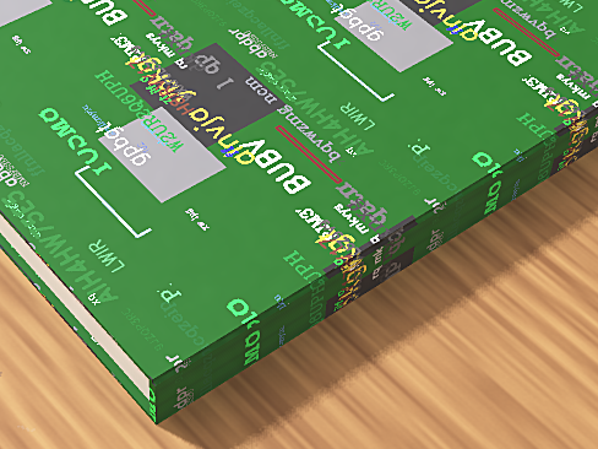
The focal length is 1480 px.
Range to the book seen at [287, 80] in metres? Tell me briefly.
Looks like 0.345 m.
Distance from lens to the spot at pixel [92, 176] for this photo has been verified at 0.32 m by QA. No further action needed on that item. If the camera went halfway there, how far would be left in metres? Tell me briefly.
Going by the figure you gave, it's 0.16 m.
